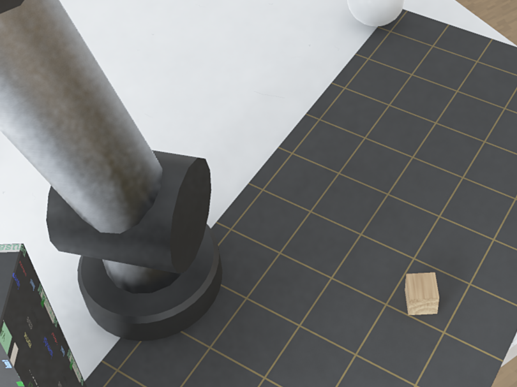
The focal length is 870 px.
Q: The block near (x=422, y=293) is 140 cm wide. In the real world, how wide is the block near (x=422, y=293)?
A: I think there's been a mix-up: it looks like 2.7 cm, not 140 cm.
